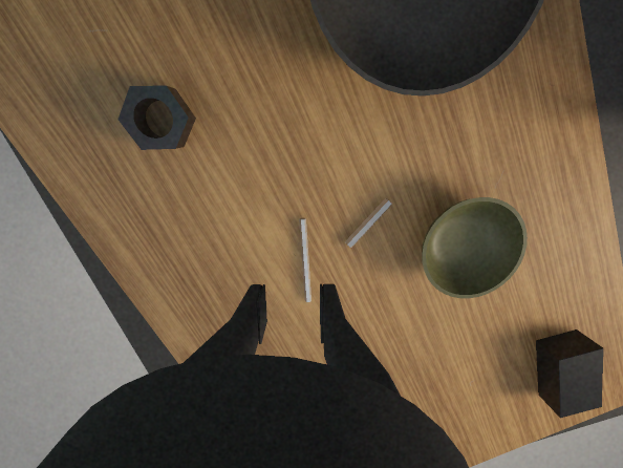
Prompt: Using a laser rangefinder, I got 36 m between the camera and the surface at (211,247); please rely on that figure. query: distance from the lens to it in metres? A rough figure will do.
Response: Roughly 0.27 m. The 36 m figure must have the wrong number or unit.

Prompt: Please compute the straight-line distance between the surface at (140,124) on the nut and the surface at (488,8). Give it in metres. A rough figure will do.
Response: Around 0.24 m

